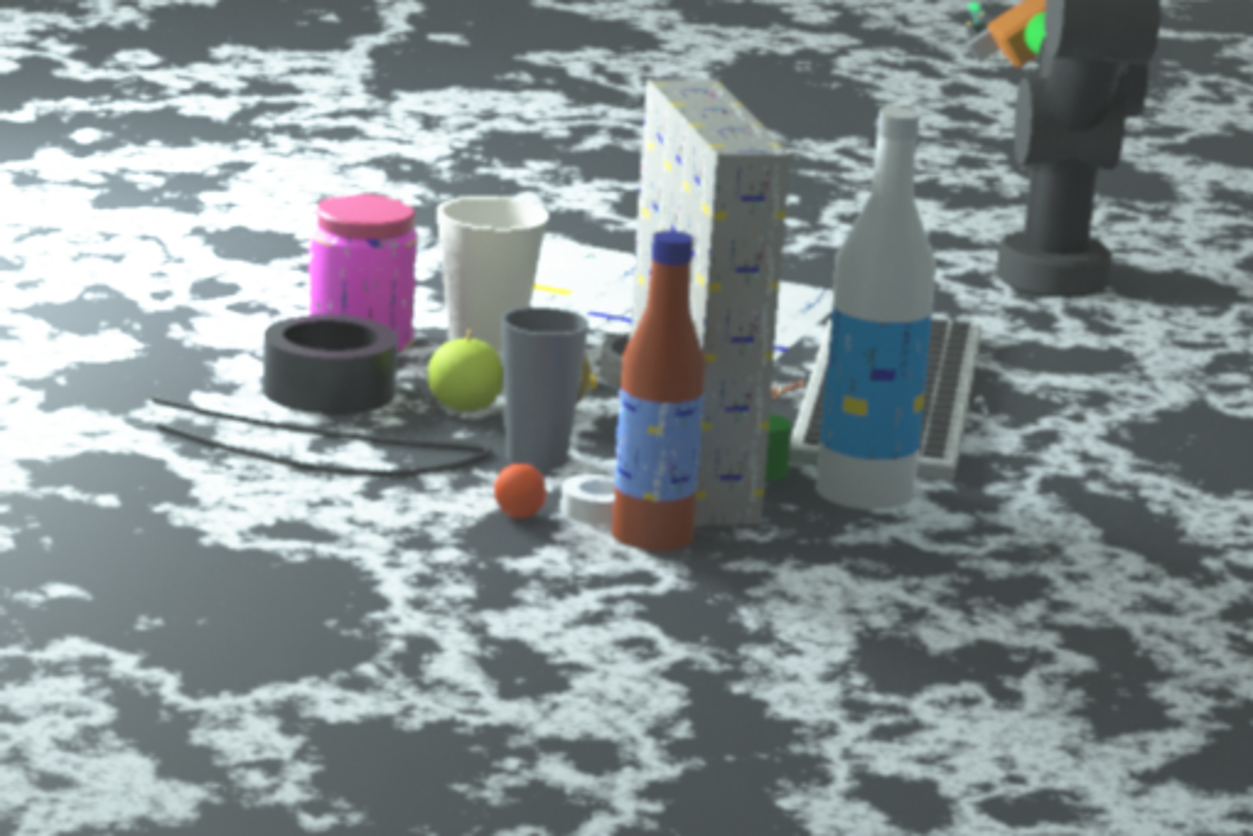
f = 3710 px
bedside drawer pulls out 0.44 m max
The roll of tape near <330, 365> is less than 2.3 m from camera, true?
No.

